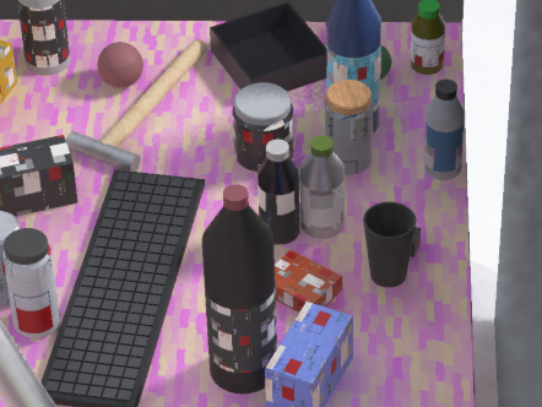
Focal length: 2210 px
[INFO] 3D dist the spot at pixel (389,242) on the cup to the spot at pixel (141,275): 1.1 feet.
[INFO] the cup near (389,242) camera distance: 9.5 feet.
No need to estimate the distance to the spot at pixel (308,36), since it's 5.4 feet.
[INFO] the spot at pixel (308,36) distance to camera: 5.4 feet.
